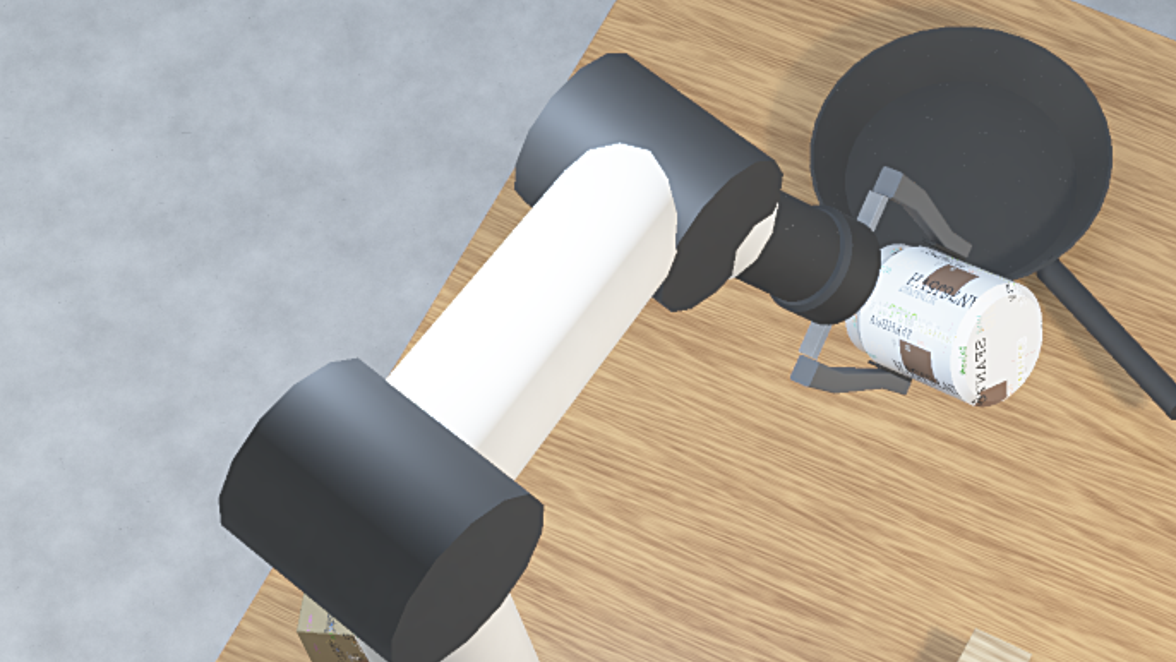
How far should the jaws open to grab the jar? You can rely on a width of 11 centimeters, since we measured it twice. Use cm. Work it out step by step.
Actual span = 11.0 cm (from the question)
So the width is 11.0 cm.
